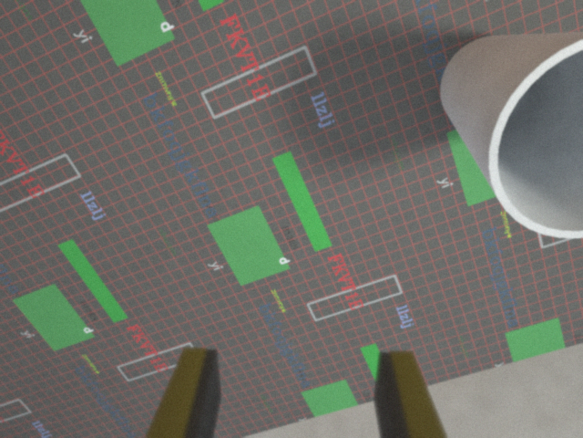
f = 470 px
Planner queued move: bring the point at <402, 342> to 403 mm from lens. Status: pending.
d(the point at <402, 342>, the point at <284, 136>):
177 mm
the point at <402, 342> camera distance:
346 mm
